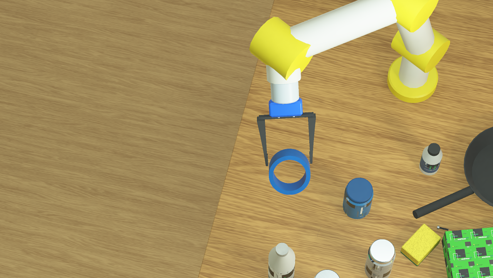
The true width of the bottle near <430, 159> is 5 cm.
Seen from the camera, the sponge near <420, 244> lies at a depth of 298 cm.
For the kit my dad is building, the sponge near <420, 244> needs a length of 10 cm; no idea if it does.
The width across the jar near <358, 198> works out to 7 cm.
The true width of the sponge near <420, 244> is 6 cm.
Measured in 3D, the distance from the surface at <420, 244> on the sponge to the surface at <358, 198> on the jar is 20 cm.
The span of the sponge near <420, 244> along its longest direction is 9 cm.
